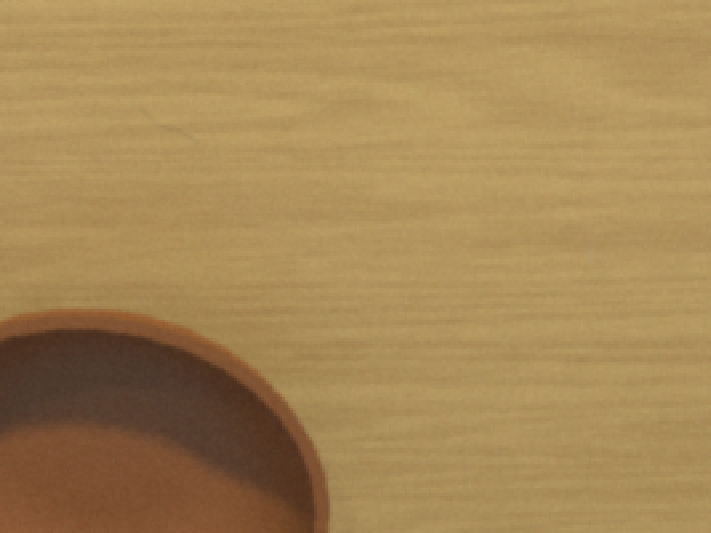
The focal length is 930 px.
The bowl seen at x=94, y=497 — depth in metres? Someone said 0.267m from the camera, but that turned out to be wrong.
Roughly 0.212m.
